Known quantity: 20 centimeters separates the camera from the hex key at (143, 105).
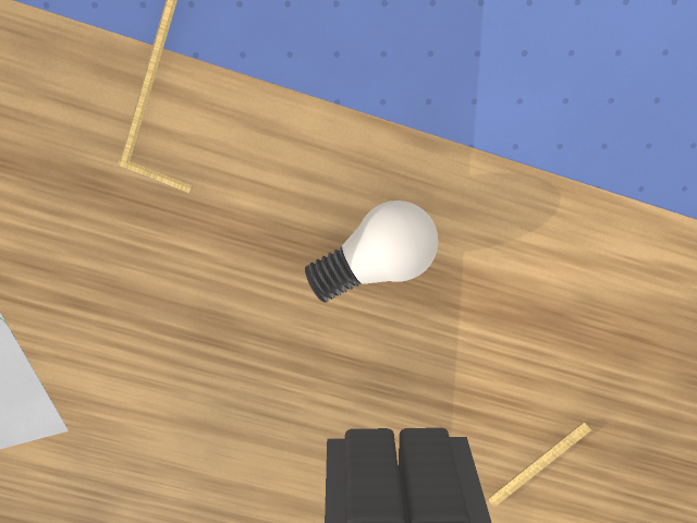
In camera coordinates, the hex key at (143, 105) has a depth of 20 centimeters.
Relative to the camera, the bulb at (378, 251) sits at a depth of 20 centimeters.
